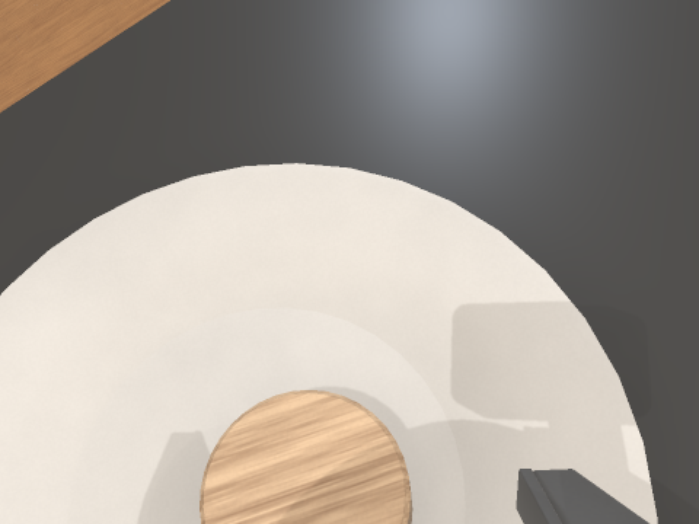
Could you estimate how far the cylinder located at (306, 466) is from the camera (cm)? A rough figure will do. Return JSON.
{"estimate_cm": 16}
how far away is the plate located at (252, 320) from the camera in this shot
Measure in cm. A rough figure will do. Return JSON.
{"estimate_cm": 21}
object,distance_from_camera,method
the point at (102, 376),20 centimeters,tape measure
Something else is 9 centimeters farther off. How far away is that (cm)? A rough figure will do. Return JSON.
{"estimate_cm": 29}
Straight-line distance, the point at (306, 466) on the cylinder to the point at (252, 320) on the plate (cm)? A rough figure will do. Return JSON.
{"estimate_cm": 6}
